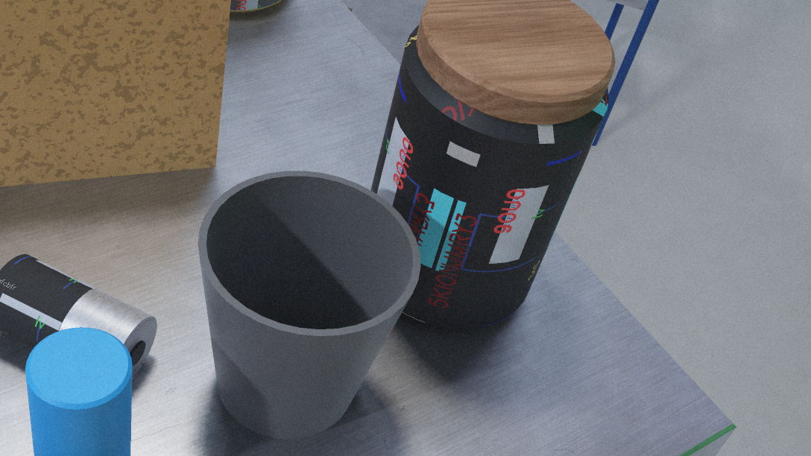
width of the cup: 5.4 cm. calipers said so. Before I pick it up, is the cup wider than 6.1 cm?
No.
